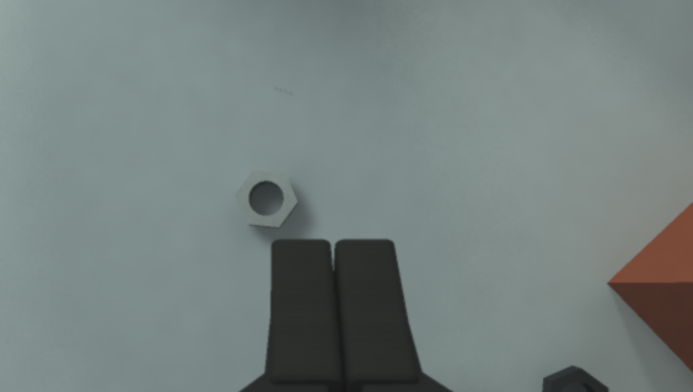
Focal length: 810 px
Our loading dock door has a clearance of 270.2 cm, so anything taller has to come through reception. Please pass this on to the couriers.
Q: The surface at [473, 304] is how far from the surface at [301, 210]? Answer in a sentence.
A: As the crow flies, the surface at [301, 210] to the surface at [473, 304] is 4.6 cm.
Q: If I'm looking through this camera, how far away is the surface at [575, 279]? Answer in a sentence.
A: The distance from the camera to the surface at [575, 279] is 19.4 cm.
